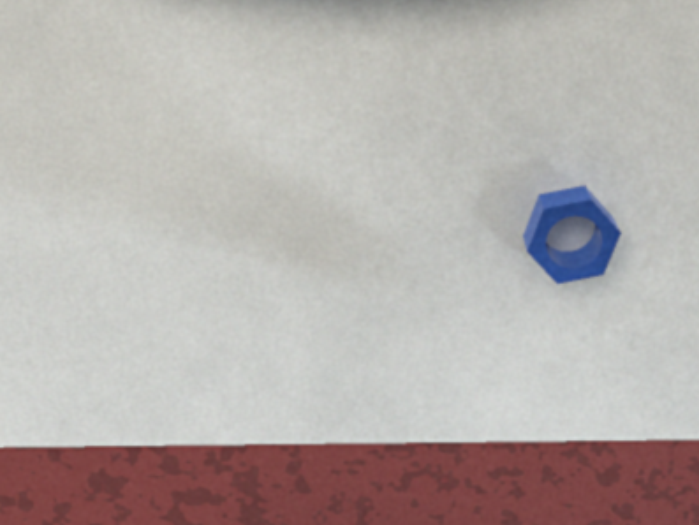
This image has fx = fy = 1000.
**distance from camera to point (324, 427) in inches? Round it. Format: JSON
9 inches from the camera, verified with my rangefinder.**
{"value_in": 9}

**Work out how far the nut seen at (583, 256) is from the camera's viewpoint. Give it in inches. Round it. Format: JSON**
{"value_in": 8}

